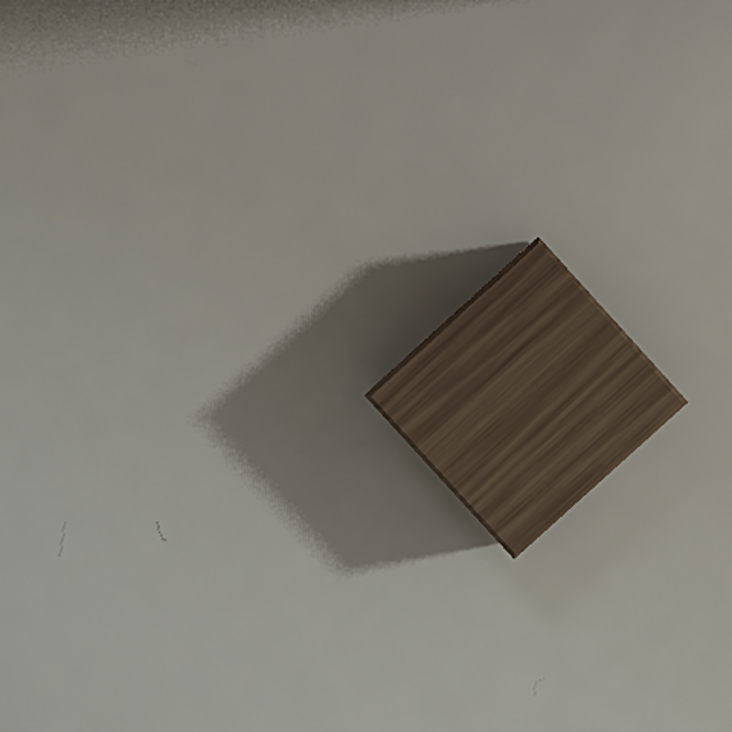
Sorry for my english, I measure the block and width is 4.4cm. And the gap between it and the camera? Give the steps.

Real span: about 4.4 cm (from the question)
Opposite edges: (440, 476), (612, 319)
Apparent span = sqrt((612 - 440)^2 + (476 - 319)^2) = 233 px
Focal length: about 1640 px
Depth = focal length * real span / apparent span = 1640 * 4.4 / 233 = 31.0 cm
